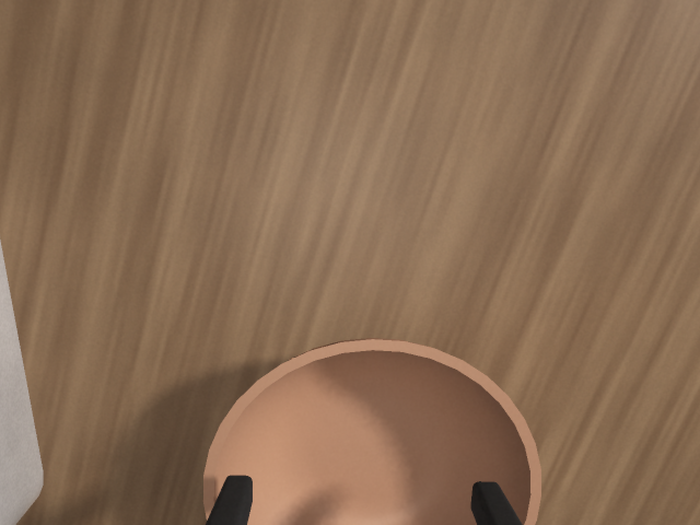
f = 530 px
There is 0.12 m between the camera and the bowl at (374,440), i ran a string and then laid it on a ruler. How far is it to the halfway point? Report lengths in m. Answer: 0.06 m
